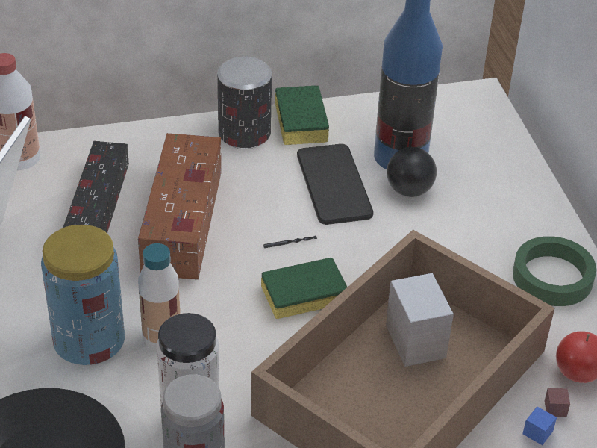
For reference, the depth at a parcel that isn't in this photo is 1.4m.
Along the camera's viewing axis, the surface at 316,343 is 1.4m out.
